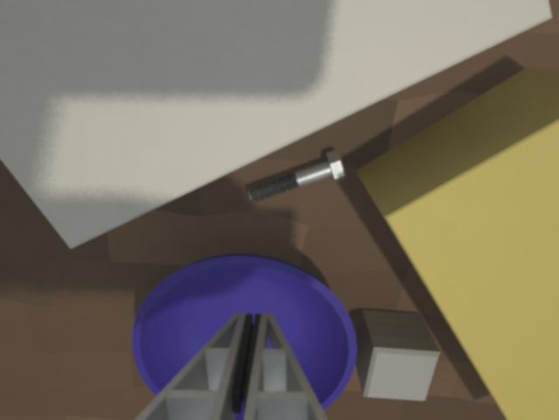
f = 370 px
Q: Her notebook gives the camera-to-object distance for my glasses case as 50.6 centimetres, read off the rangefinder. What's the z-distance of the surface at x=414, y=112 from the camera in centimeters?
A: Measured from the camera, the surface at x=414, y=112 is 12.5 centimetres away.
